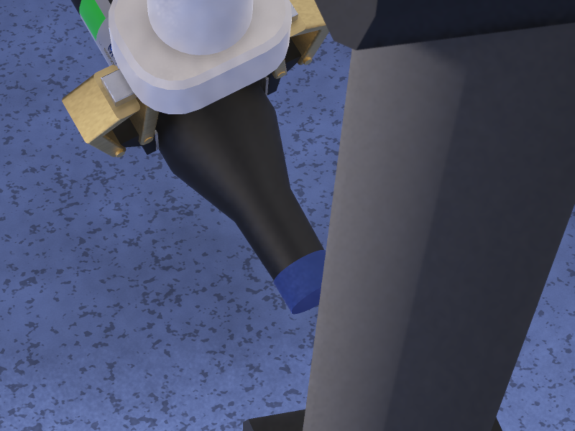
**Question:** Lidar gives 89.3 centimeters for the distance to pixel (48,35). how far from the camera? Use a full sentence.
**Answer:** Along the camera's viewing axis, pixel (48,35) is 89.3 centimeters out.

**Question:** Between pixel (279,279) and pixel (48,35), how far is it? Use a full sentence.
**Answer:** The Euclidean distance from pixel (48,35) to pixel (279,279) measures 34.1 centimeters.

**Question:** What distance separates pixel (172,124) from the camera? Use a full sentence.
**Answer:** Pixel (172,124) has a depth from the camera of 64.2 centimeters.

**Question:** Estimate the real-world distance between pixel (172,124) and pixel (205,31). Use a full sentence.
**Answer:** Pixel (172,124) and pixel (205,31) are 9.7 centimeters apart.

